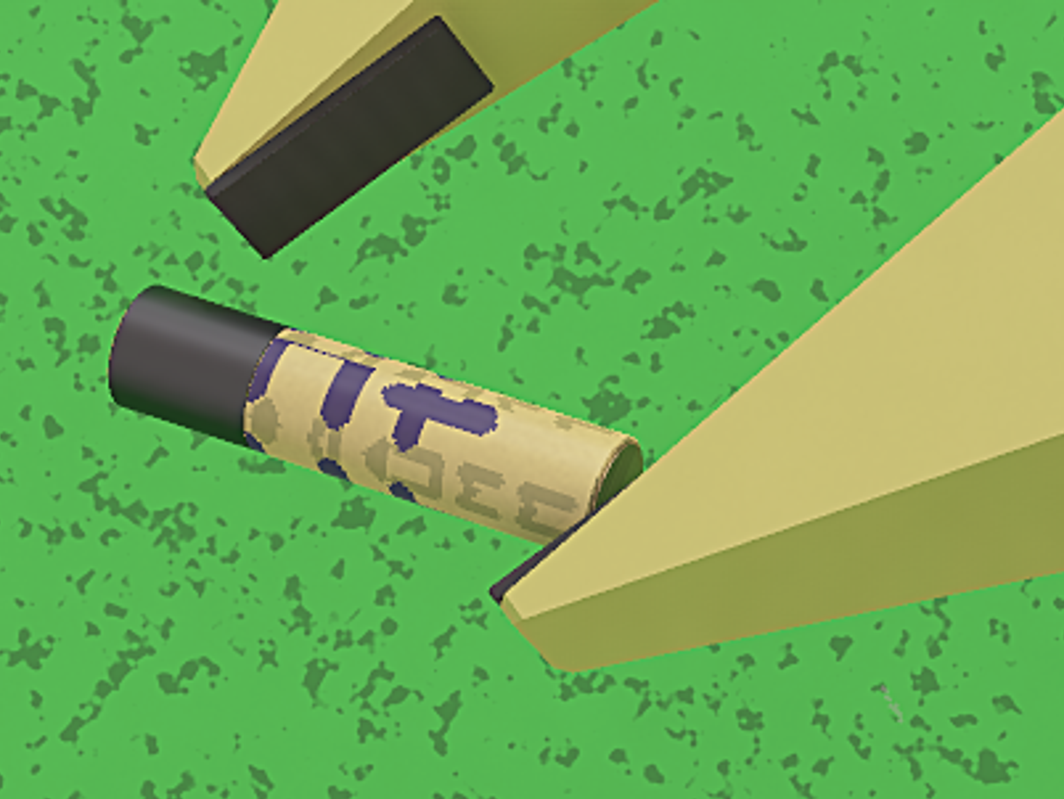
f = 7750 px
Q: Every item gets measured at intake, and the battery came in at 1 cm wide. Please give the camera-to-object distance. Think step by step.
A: Actual size ≈ 1.0 cm (as stated)
Edges: (352, 483), (392, 360)
Size in the image = √((392 - 352)² + (483 - 360)²) = 129 px
Distance from the camera = focal length × actual size / size in the image = 7750 × 1.0 / 129 = 60.1 cm
